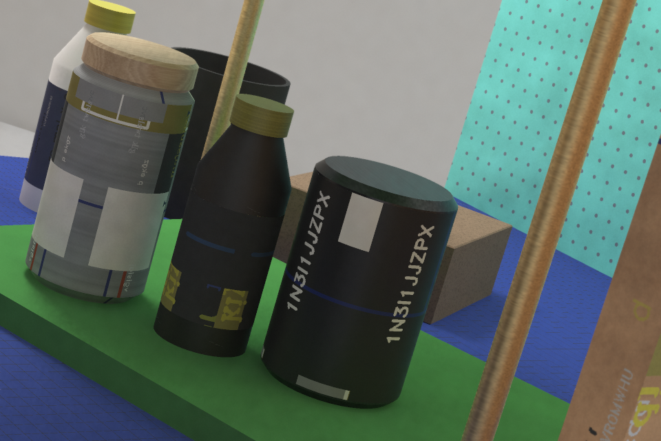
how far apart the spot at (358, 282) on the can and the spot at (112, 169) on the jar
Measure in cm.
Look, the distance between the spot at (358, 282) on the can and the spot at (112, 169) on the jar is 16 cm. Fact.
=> 16 cm
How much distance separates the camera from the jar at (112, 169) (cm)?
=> 97 cm
